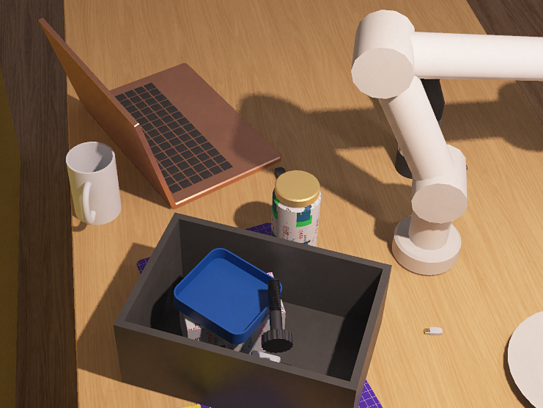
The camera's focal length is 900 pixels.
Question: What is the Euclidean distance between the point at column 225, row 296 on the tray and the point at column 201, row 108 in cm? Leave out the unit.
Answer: 48.8

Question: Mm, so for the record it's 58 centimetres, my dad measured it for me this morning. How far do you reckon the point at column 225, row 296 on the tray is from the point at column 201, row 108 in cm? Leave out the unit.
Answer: 58

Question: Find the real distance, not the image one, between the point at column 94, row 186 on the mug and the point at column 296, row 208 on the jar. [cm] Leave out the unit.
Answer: 36

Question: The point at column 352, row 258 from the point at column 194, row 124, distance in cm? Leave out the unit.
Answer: 56

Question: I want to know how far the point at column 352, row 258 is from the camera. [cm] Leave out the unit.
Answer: 138.5

